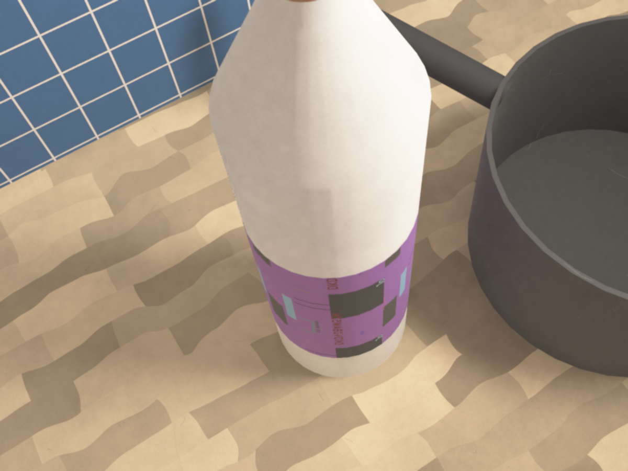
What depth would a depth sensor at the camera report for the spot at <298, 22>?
22.7 cm.
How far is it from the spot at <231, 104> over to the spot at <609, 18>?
29.4 cm.
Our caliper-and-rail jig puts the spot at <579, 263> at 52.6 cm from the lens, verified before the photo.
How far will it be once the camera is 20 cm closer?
32.6 cm.
